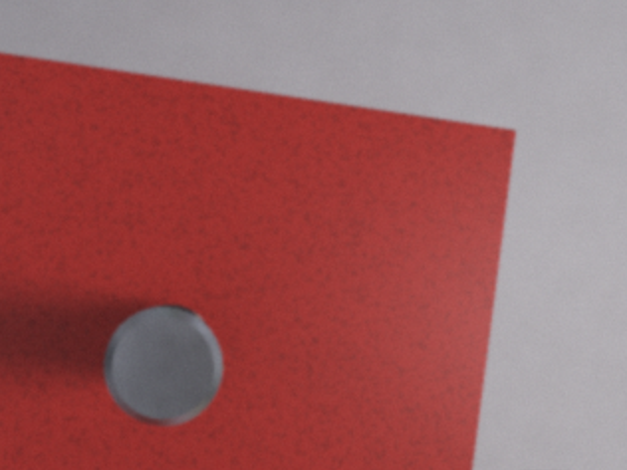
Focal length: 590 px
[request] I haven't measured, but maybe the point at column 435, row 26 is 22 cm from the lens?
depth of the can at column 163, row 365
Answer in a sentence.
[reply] The can at column 163, row 365 is at a depth of 24.5 cm.
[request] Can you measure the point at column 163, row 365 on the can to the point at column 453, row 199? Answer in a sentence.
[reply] Measured point to point, the point at column 163, row 365 on the can and the point at column 453, row 199 are 25.3 cm apart.
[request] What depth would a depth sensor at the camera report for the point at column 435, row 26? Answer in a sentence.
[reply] The depth at the point at column 435, row 26 is 127.2 cm.
